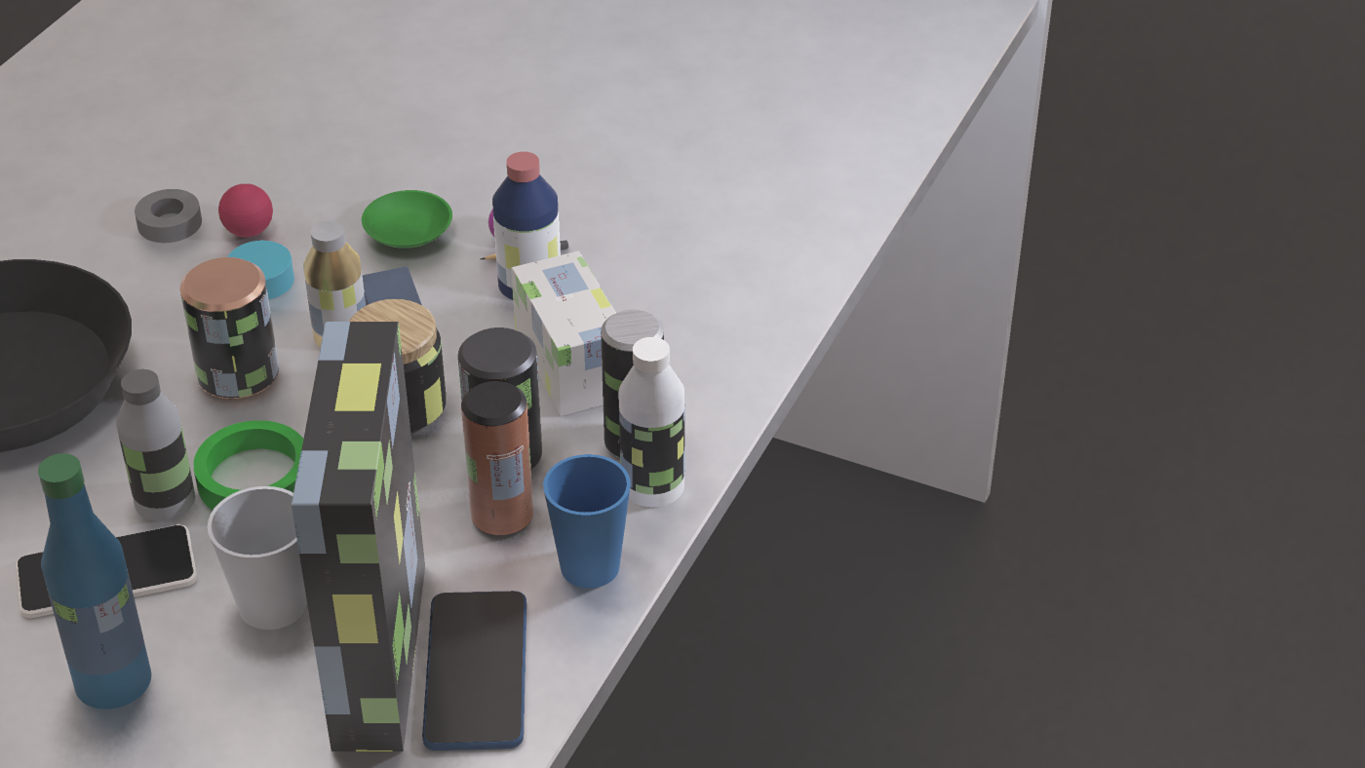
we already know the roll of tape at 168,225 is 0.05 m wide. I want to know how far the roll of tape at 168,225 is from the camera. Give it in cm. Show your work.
Real size ~ 5.0 cm (as stated)
Endpoints: (136, 222), (199, 209)
Size in pixels = sqrt((199 - 136)**2 + (222 - 209)**2) = 64 px
Focal length ~ 2250 px
Depth = focal length * real size / size in pixels = 2250 * 5.0 / 64 = 175.8 cm
